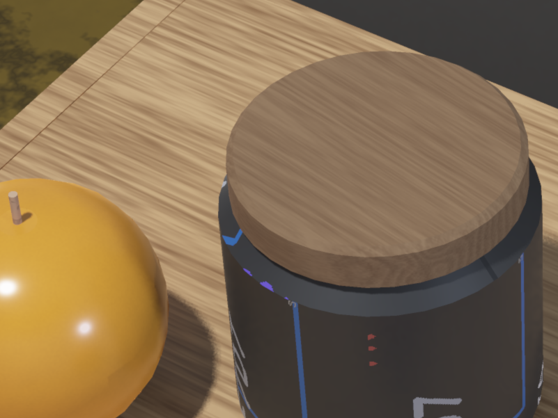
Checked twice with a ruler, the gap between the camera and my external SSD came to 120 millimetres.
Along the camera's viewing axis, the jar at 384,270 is 760 millimetres out.
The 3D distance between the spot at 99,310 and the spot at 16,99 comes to 1940 millimetres.
